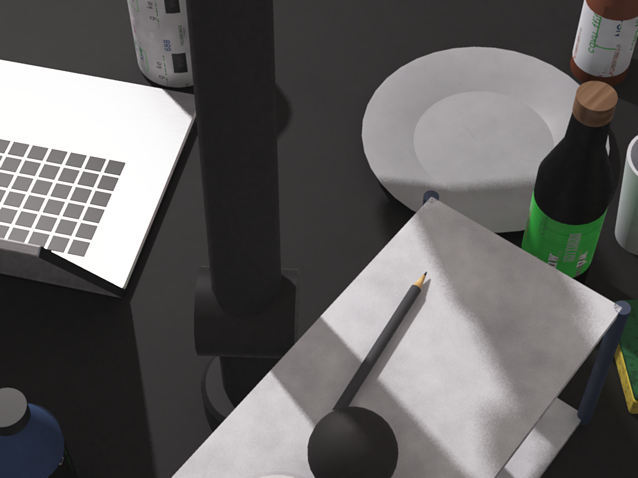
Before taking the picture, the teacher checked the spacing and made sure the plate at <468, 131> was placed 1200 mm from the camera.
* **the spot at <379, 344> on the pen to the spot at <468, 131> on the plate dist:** 403 mm.
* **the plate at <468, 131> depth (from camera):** 1200 mm.
